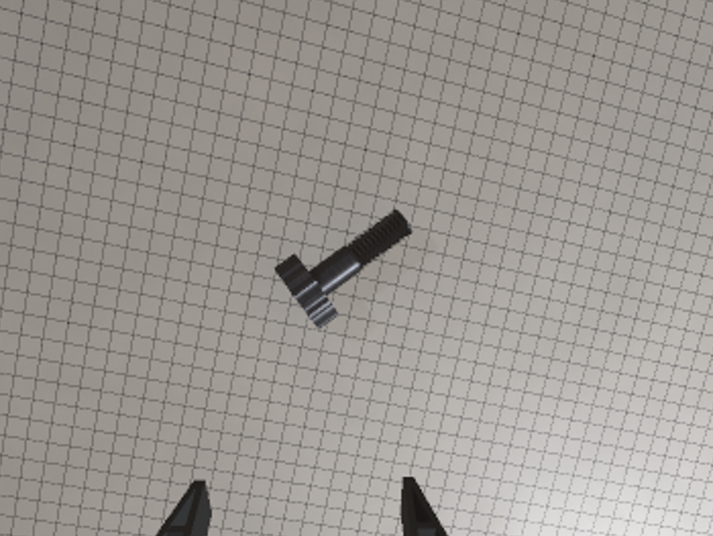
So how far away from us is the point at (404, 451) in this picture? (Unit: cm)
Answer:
30.9 cm
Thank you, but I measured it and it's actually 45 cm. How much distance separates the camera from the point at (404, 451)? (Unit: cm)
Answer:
45 cm
